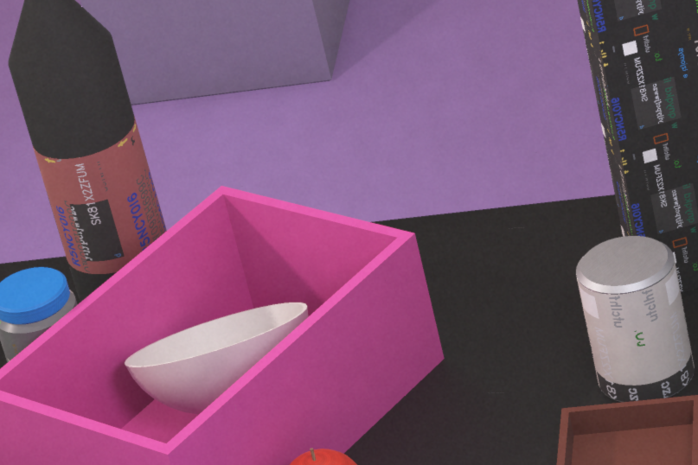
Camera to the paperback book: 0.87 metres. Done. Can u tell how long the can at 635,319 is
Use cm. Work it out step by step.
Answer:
Distance from the camera ≈ 234.0 cm
Edges: (619, 238), (650, 398)
Size in pixels = √((650 − 619)² + (398 − 238)²) = 163 px
Focal length ≈ 3110 px
True size = distance from the camera × size in pixels ÷ focal length = 234.0 × 163 ÷ 3110 = 12.3 cm
